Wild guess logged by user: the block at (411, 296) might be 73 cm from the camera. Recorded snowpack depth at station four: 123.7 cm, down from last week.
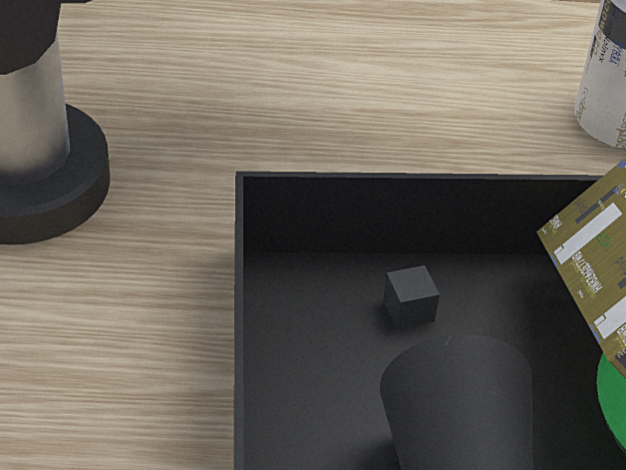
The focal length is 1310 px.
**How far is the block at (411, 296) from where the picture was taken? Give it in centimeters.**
85.7 cm

